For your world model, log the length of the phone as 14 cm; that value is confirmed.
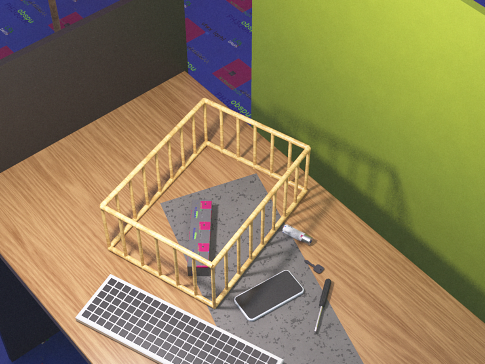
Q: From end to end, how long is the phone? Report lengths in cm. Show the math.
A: Actual size = 14.0 cm (your figure)
So the length is 14.0 cm.
